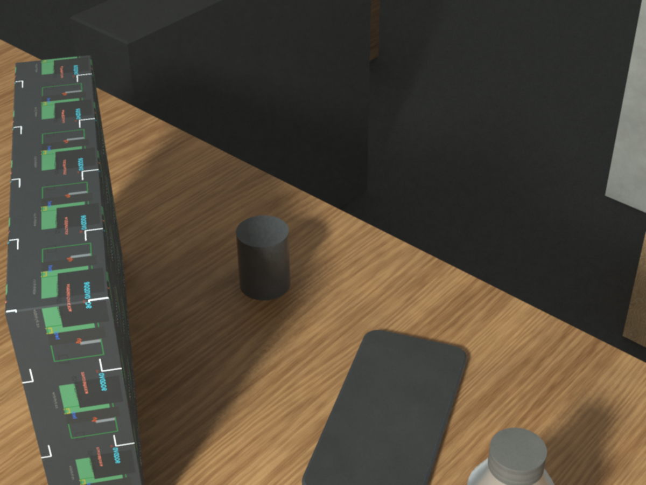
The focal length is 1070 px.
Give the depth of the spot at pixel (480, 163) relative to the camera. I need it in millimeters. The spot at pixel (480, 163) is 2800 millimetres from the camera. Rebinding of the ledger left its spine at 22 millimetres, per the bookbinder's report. 2800 mm
